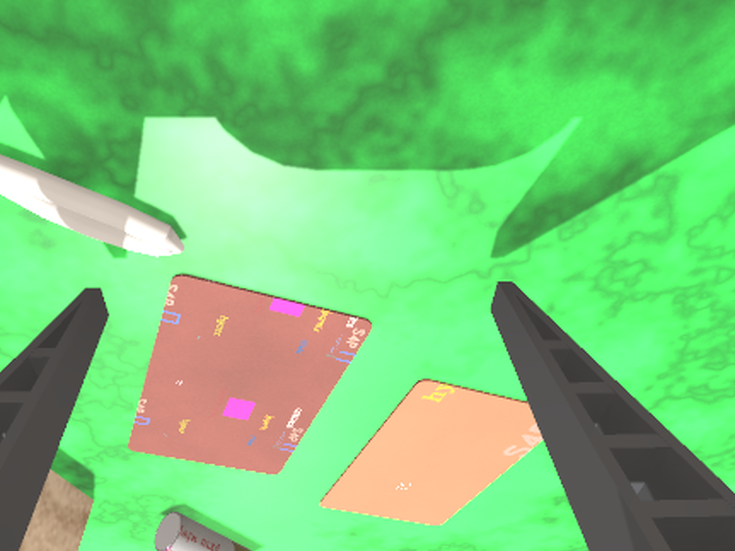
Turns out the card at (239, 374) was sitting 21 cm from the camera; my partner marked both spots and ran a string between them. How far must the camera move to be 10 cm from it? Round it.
That comes to 11 cm.
